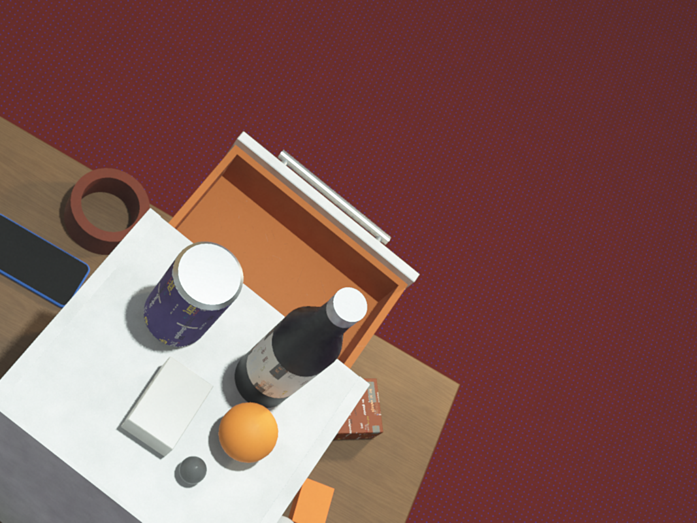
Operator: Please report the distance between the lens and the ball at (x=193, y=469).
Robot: ~115cm
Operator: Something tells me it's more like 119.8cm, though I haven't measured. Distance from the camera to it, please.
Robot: ~115cm
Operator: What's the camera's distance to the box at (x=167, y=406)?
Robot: ~115.6cm
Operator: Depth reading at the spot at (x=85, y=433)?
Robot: ~115cm
